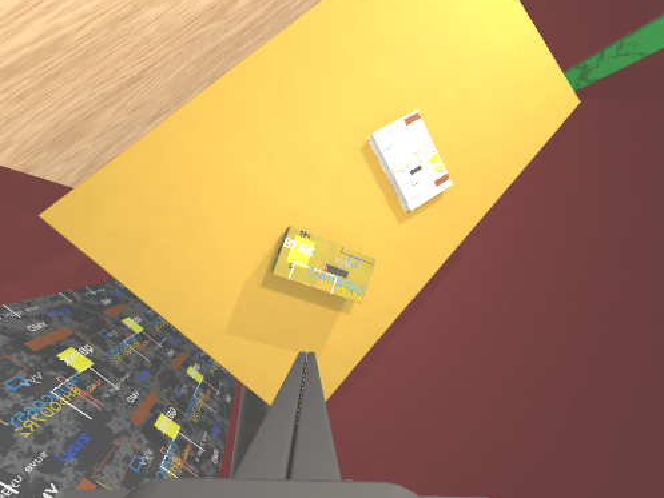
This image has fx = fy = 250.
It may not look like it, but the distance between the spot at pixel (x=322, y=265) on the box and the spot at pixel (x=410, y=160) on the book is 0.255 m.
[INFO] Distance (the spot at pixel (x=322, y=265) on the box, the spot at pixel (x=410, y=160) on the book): 0.255 m.
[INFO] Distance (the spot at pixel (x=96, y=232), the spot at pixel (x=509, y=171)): 0.75 m.
